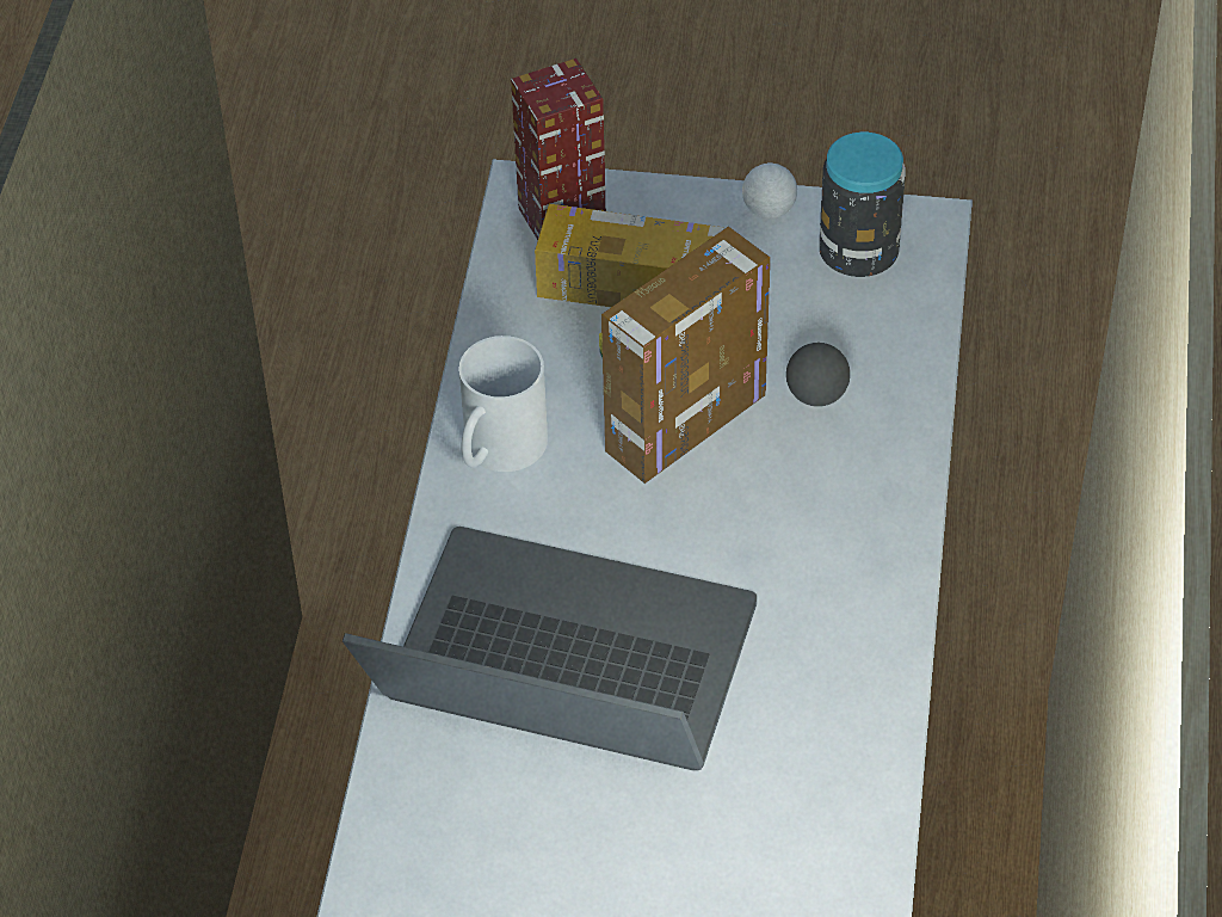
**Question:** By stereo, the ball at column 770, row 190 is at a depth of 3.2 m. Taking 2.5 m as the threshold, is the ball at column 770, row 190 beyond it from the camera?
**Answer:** Yep.

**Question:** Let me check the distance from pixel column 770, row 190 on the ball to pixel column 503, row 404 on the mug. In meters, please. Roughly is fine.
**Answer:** ~0.4 m.

